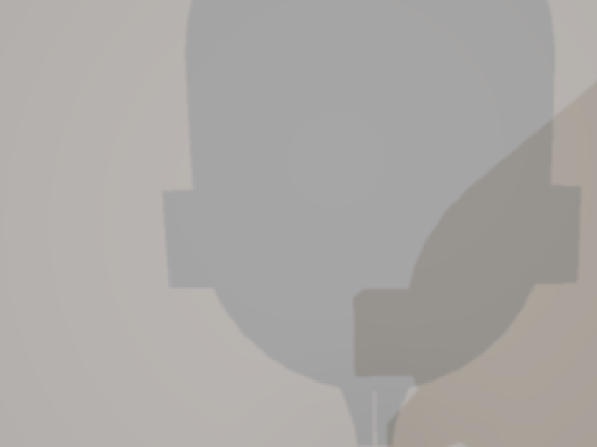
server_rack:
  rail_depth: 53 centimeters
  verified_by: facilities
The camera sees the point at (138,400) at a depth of 17.6 centimeters.
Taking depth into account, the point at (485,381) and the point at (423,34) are 8.9 centimeters apart.
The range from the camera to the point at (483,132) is 15.5 centimeters.
